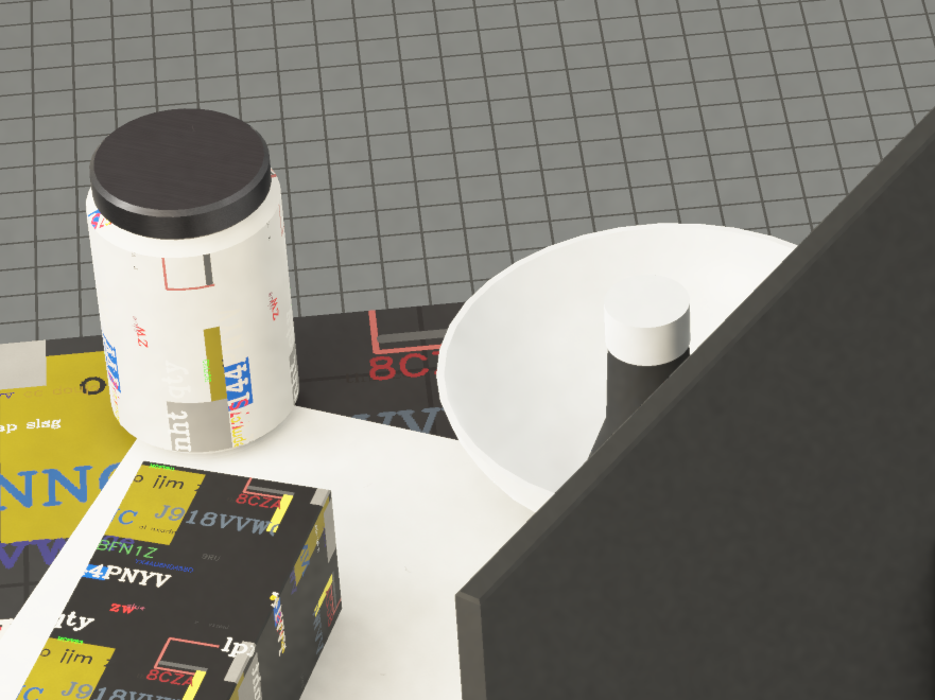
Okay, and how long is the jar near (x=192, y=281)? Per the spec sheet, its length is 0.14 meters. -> 0.14 meters
